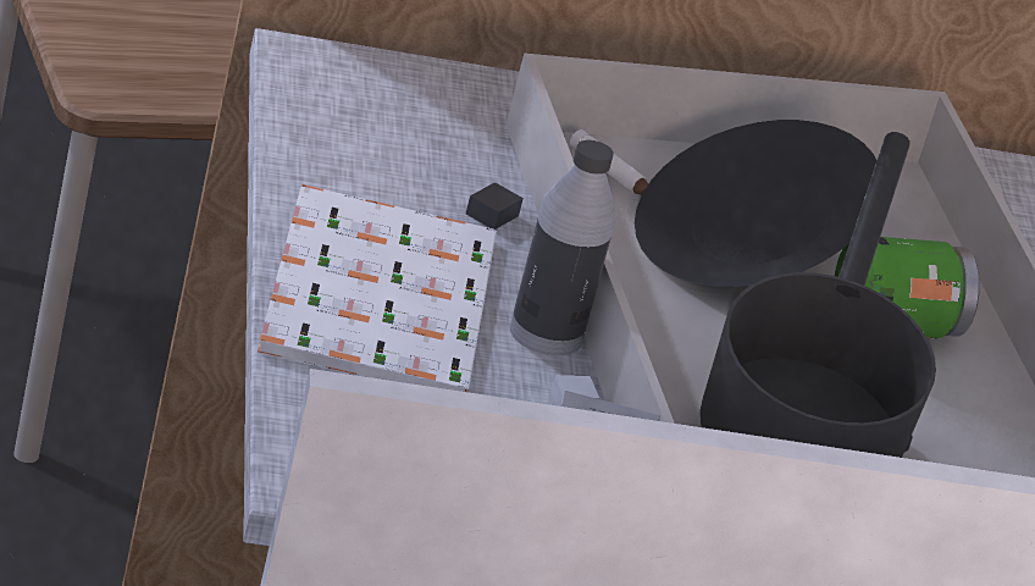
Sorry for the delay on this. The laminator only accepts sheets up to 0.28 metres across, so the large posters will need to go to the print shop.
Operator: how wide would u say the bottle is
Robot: 0.06 metres
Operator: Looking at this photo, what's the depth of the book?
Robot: 3.06 metres
